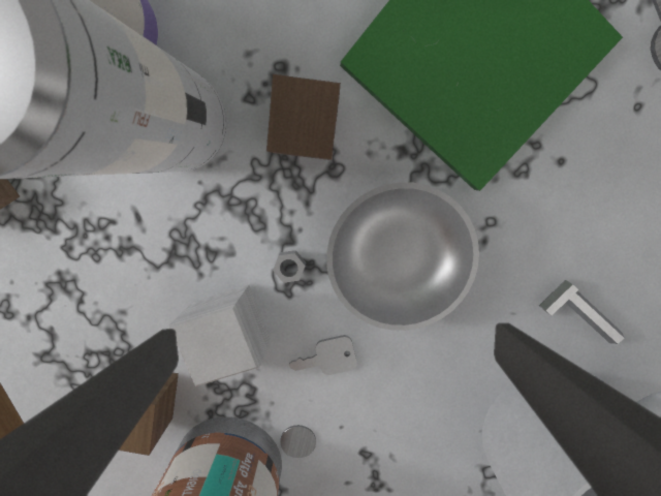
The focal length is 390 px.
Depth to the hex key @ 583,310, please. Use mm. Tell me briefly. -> The camera depth at the hex key @ 583,310 is 222mm.
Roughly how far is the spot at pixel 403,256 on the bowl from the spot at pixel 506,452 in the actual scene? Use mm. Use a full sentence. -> Between the spot at pixel 403,256 on the bowl and the spot at pixel 506,452, the distance is 123mm.
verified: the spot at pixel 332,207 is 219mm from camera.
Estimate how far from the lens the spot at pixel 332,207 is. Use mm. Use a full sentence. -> The distance from the camera to the spot at pixel 332,207 is 219mm.
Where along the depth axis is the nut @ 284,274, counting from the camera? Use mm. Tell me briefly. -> The camera sees the nut @ 284,274 at a depth of 221mm.
